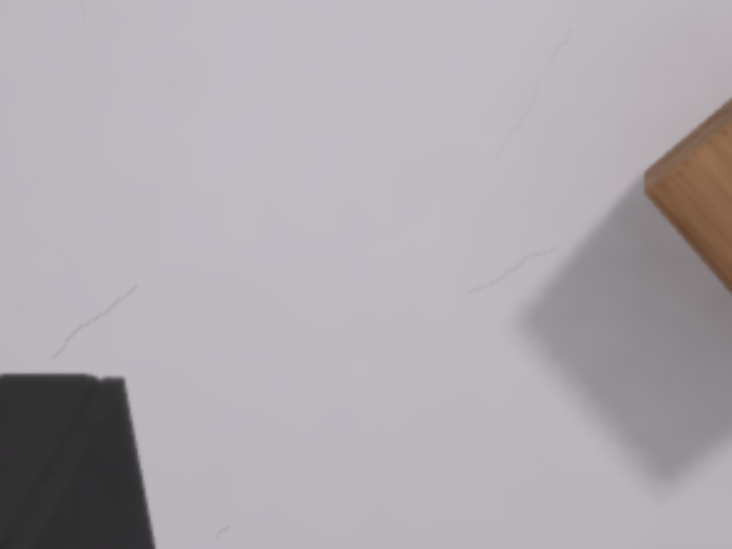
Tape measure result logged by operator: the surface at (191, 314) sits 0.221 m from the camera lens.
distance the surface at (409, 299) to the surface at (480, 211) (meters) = 0.022
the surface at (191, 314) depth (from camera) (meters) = 0.221
